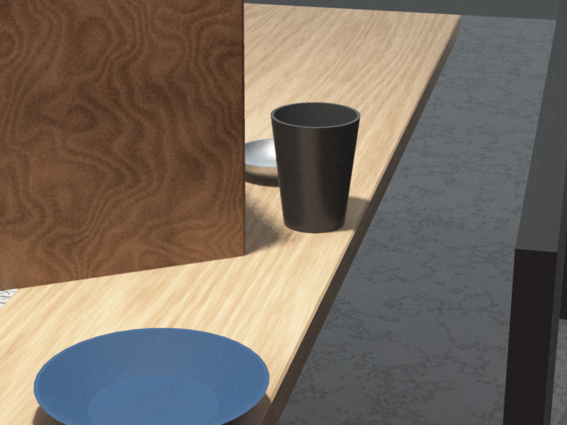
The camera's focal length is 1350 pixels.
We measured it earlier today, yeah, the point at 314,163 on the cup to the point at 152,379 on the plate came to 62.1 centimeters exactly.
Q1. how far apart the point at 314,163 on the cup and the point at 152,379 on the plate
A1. 62.1 centimeters

